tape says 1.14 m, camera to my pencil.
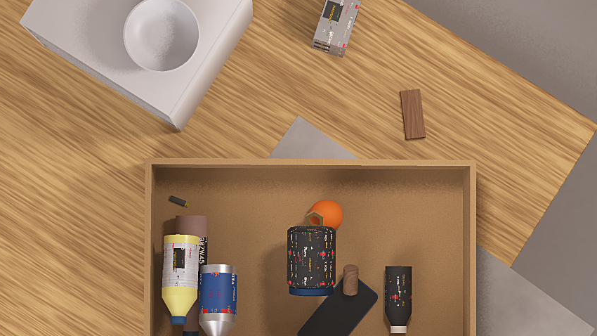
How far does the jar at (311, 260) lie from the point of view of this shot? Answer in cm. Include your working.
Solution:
Actual size ≈ 12.8 cm
Edges: (311, 225), (311, 296)
Apparent size = 296 - 225 = 71 px
Focal length ≈ 2440 px
Distance from the camera = focal length * actual size / apparent size = 2440 * 12.8 / 71 = 439.9 cm
